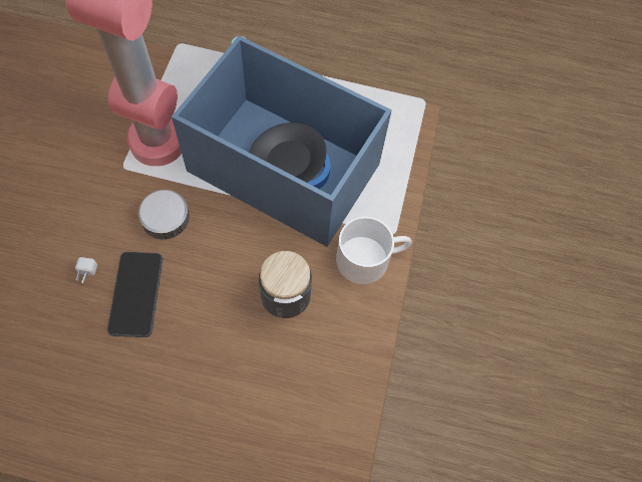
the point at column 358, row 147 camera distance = 121 cm
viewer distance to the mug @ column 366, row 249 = 116 cm
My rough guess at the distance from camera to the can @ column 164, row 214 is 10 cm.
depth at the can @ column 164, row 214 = 114 cm
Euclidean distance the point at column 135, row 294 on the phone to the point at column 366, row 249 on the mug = 40 cm
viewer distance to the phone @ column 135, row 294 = 110 cm
